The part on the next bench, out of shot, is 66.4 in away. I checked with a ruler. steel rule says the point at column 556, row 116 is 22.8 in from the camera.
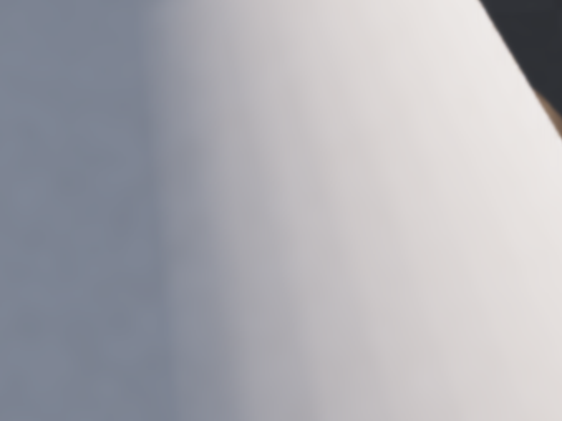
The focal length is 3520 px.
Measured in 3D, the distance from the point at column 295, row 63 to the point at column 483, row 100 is 1 in.
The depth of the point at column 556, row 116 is 22.8 in.
